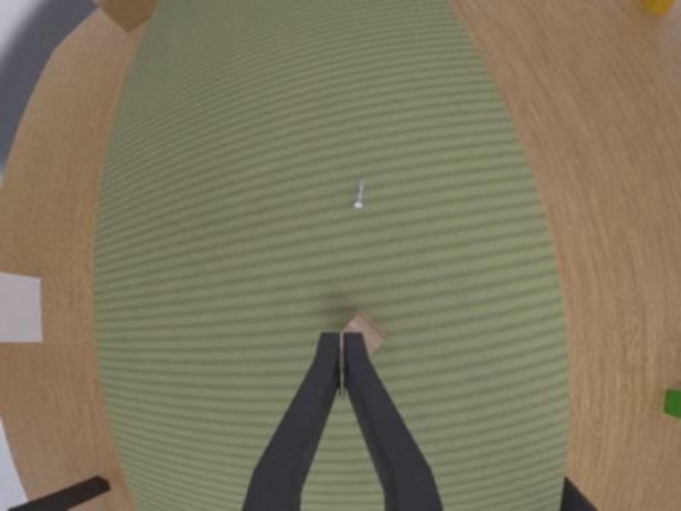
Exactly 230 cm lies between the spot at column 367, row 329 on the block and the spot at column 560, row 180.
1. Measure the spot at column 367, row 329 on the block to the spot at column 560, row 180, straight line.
230 cm
